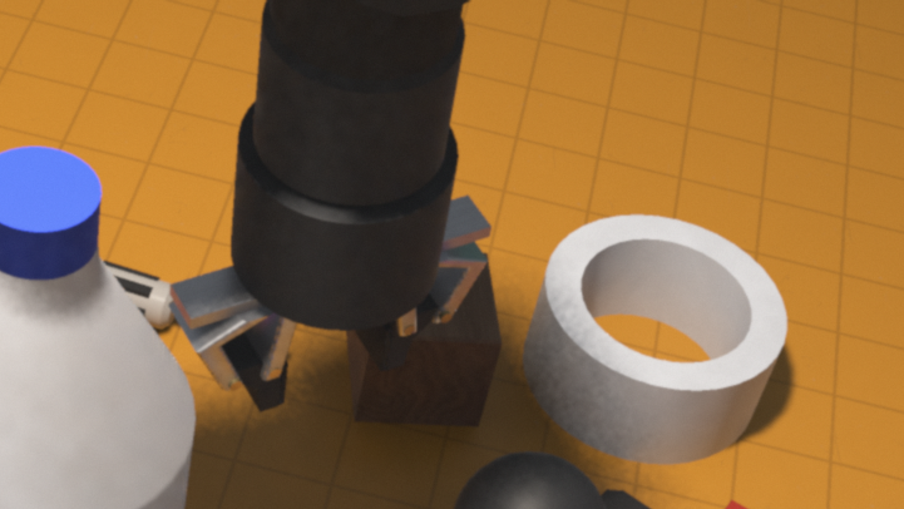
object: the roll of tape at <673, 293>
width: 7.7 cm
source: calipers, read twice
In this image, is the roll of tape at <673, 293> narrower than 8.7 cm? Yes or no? Yes
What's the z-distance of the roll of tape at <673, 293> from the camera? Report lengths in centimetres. 68.3 cm
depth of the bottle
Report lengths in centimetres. 37.3 cm
